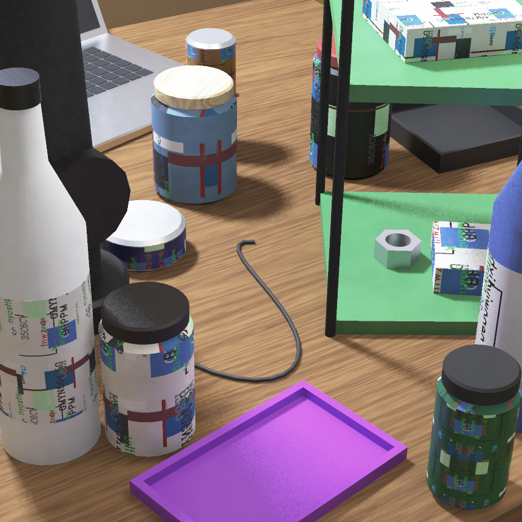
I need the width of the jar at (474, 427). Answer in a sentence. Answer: Measured across, the jar at (474, 427) comes to 0.06m.
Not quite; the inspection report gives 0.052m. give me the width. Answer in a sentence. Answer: Edge to edge, the jar at (474, 427) spans 0.052m.
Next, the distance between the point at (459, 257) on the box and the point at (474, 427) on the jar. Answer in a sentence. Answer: Going straight from the point at (459, 257) on the box to the point at (474, 427) on the jar covers 0.256m.
